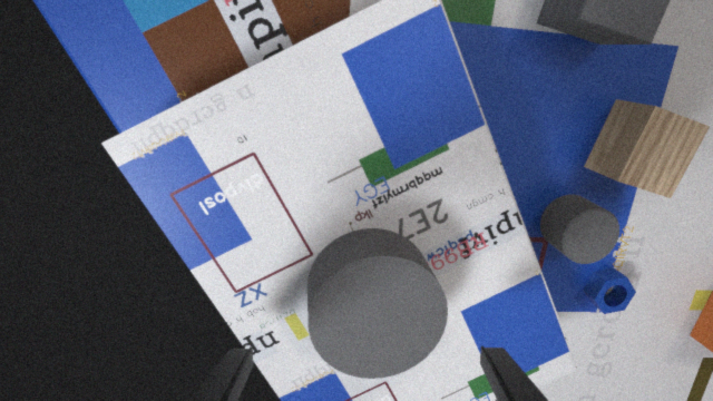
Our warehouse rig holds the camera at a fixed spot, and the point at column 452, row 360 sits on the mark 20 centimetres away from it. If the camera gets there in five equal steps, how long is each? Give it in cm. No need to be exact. 4 centimetres
